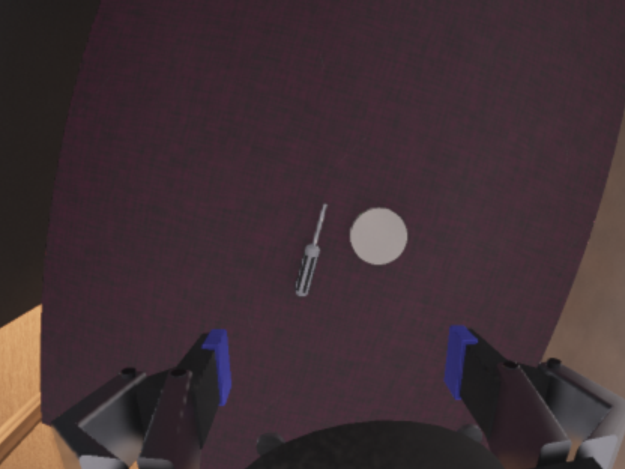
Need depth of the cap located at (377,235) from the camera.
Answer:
0.401m
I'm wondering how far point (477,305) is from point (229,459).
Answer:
0.332m
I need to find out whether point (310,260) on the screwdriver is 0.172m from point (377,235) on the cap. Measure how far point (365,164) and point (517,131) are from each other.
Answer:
0.158m
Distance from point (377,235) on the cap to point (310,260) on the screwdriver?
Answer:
0.067m
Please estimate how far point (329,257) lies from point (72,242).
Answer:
0.273m
